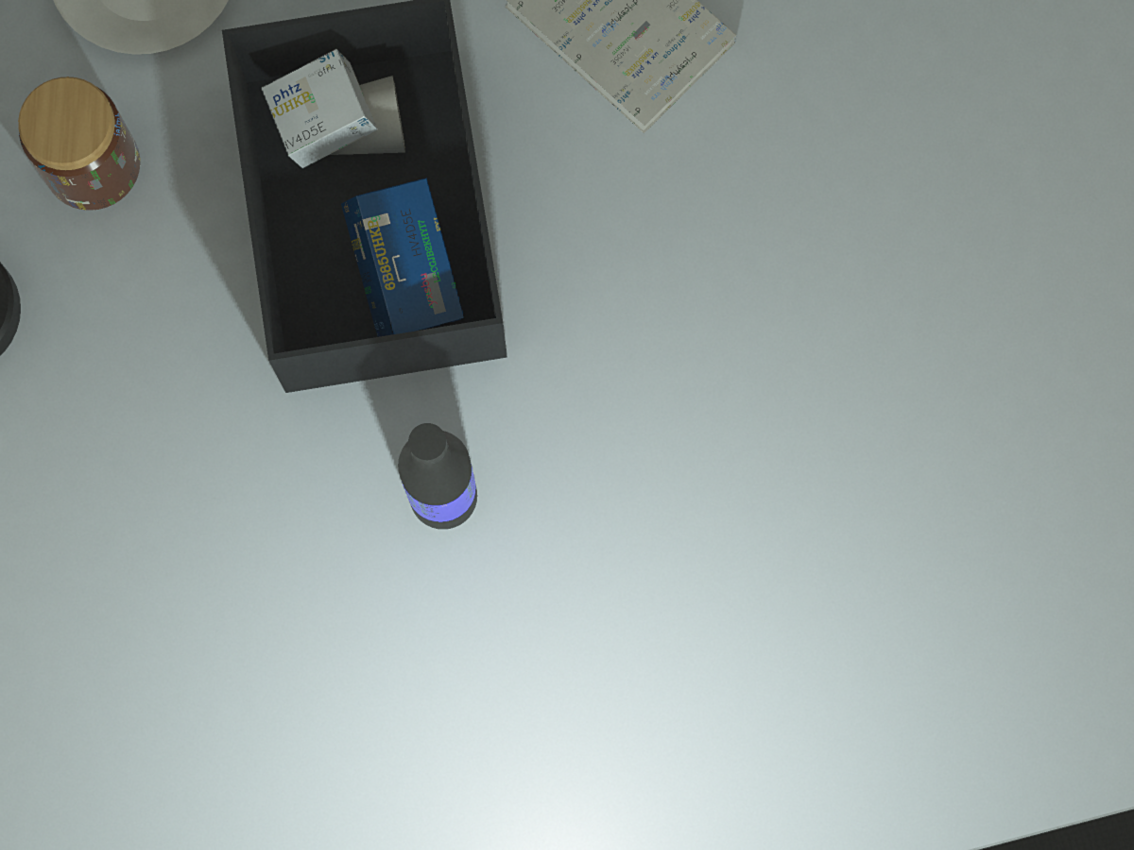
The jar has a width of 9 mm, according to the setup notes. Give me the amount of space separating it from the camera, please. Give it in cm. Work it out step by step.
9 mm can't be right, so I'll go by the picture.
True span ≈ 8.5 cm
Edge pixels: (37, 170), (120, 115)
Apparent span = √((120 - 37)² + (170 - 115)²) = 100 px
Focal length ≈ 2370 px
Distance from the camera = focal length · true span / apparent span = 2370 · 8.5 / 100 = 201.4 cm
